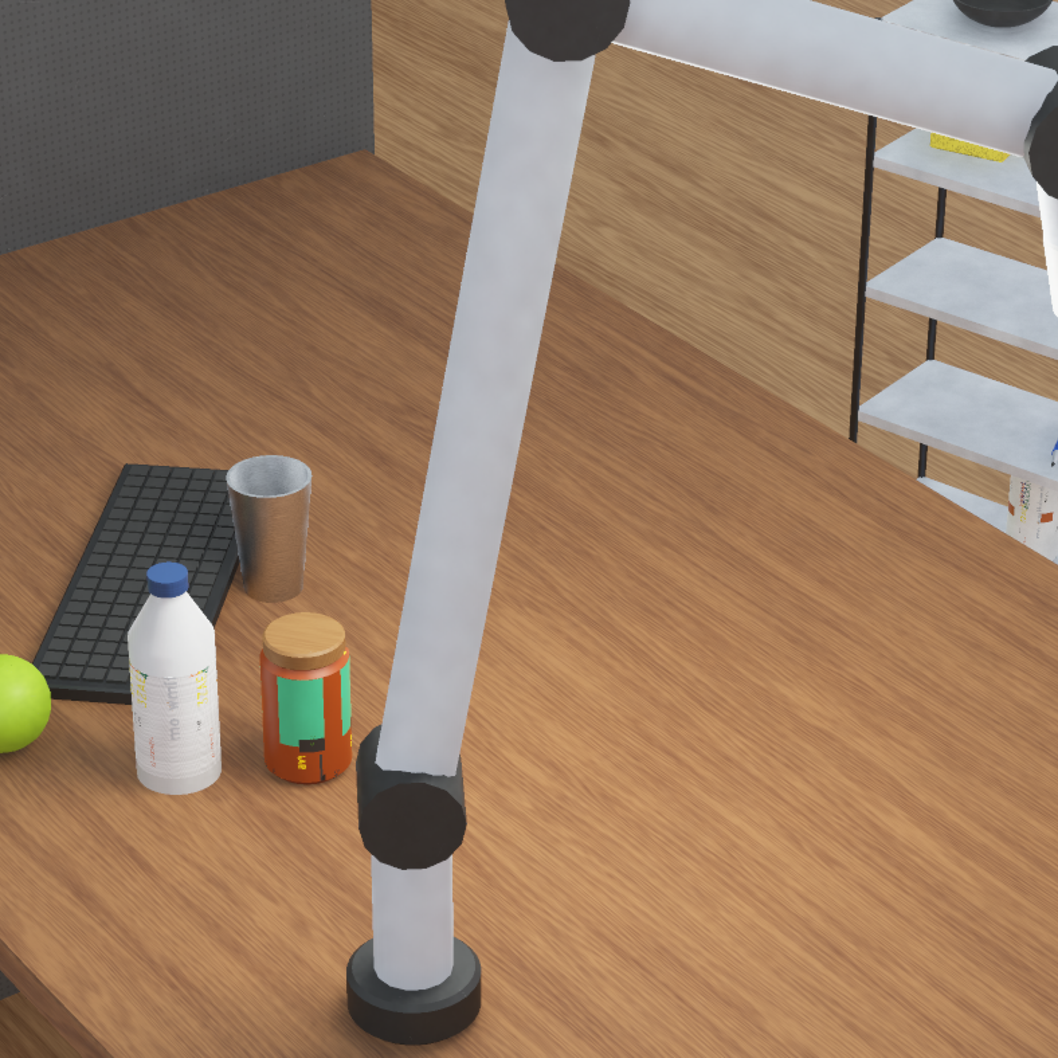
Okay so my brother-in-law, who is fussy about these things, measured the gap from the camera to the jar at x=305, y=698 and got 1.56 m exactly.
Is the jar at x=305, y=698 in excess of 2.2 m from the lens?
No.
